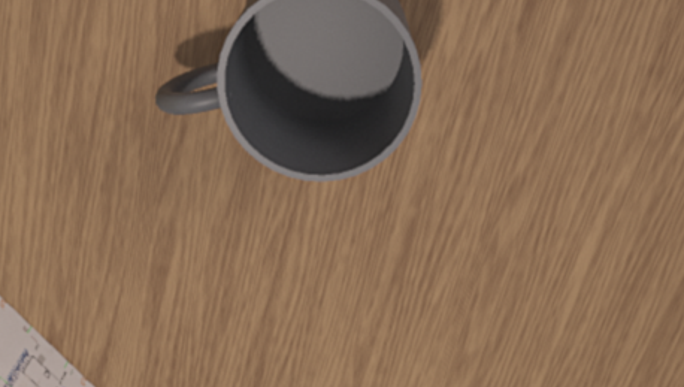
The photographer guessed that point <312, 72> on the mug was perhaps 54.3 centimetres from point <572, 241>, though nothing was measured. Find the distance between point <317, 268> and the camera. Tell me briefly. Around 50.8 centimetres.
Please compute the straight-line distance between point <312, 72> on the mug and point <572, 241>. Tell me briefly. ~17.7 centimetres
